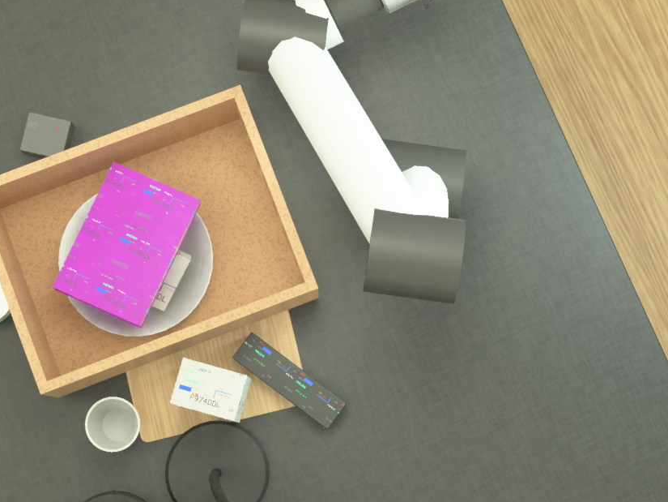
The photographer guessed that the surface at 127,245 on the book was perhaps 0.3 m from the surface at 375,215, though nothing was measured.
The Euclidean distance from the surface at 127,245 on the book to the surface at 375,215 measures 0.44 m.
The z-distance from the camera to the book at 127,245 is 2.56 m.
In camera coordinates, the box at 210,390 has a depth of 2.49 m.
